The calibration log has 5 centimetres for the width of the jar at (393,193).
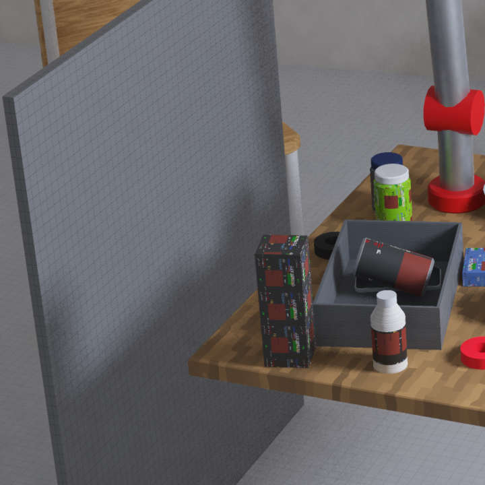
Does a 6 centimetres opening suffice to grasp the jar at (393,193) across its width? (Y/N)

Y.

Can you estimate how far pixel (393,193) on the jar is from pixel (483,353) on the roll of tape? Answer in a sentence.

Going straight from pixel (483,353) on the roll of tape to pixel (393,193) on the jar covers 39 centimetres.

